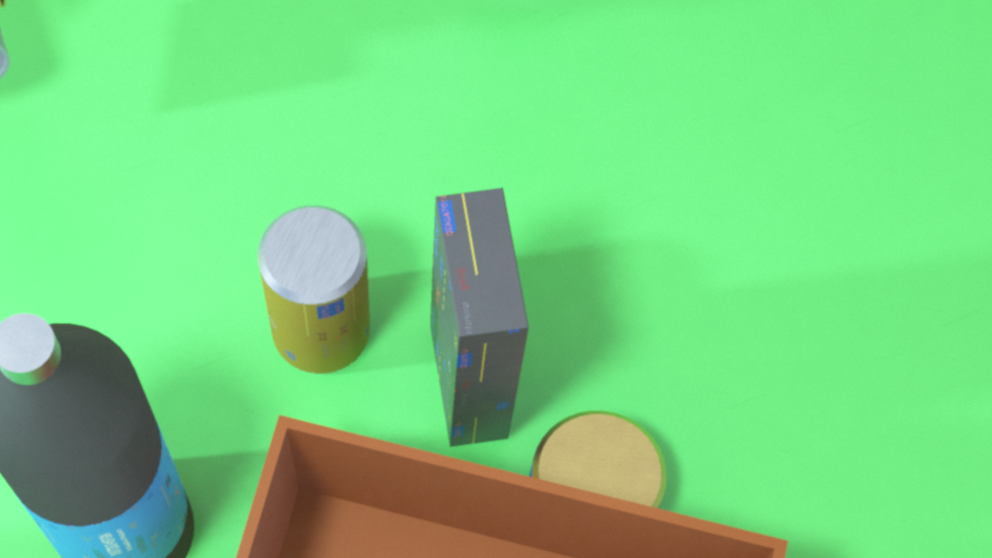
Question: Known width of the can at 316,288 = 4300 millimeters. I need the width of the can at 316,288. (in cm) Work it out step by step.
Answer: 4300 millimeters can't be right, so I'll go by the picture.
Depth ≈ 100.7 cm
Opposite edges: (263, 291), (368, 286)
Span in the image = √((368 - 263)² + (291 - 286)²) = 105 px
Focal length ≈ 1660 px
True span = depth · span in the image / focal length = 100.7 · 105 / 1660 = 6.4 cm
